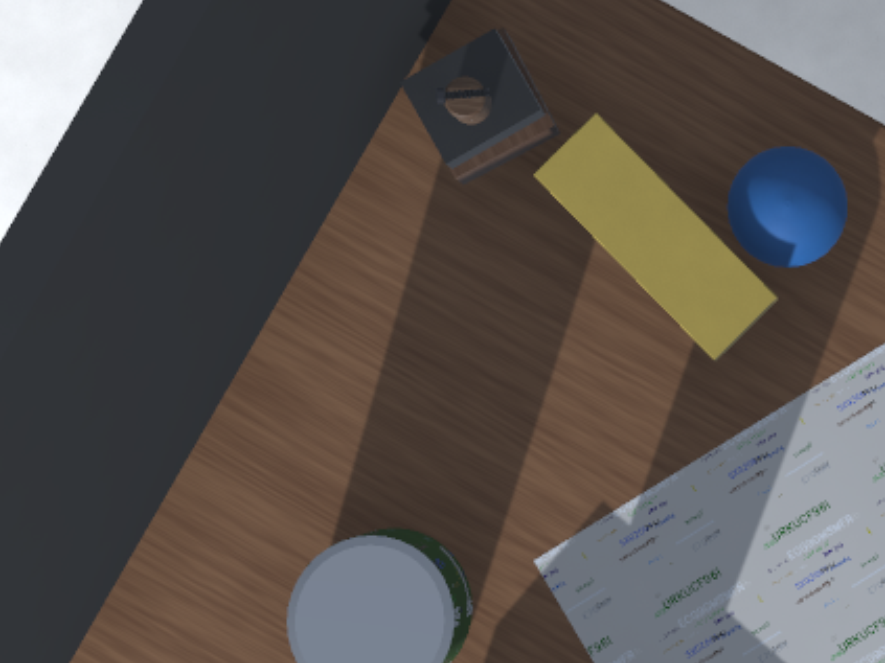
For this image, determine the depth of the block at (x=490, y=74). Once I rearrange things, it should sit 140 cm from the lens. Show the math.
True span ≈ 4.9 cm
Opposite edges: (426, 125), (520, 71)
Apparent span = sqrt((520 - 426)^2 + (125 - 71)^2) = 108 px
Focal length ≈ 3770 px
Depth = focal length * true span / apparent span = 3770 * 4.9 / 108 = 171.0 cm
